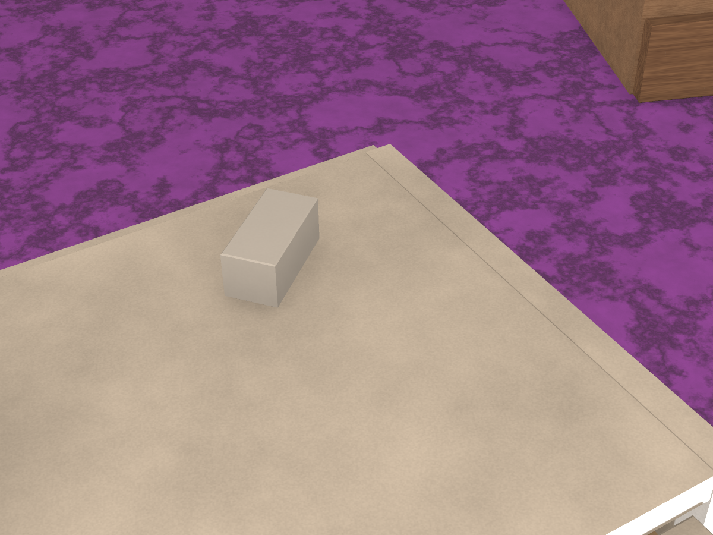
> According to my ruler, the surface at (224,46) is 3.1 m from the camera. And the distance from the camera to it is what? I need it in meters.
The depth is 3.1 m.
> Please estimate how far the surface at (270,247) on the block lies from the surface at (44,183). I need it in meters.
Straight line: 2.323 m.
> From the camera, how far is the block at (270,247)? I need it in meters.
That's 0.382 m.
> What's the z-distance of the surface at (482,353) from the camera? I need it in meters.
Depth: 0.369 m.
